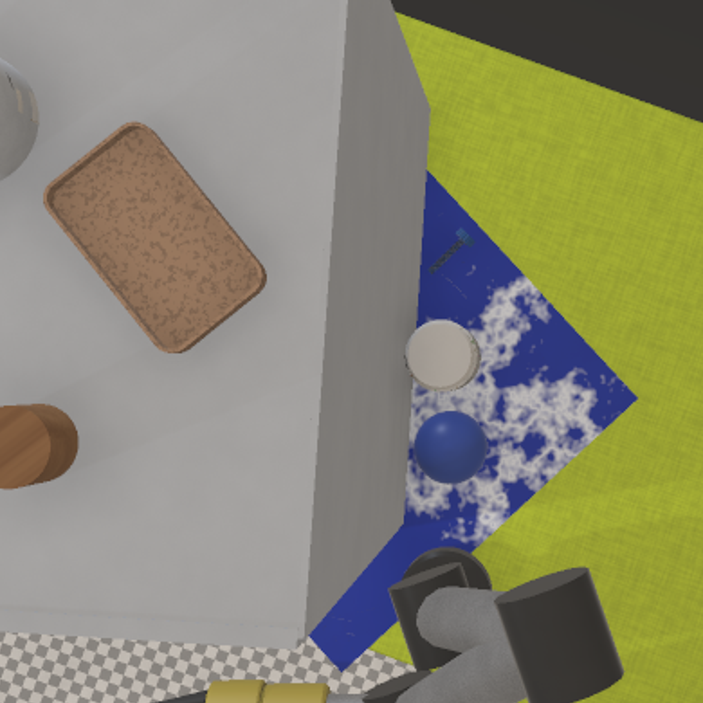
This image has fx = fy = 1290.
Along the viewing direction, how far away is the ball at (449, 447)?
114 centimeters
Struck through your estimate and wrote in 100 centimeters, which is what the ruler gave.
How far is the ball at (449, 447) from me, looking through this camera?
100 centimeters
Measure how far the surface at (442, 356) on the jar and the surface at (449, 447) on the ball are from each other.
8.1 centimeters
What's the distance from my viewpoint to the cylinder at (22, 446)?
55.9 centimeters
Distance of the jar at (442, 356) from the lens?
96.4 centimeters
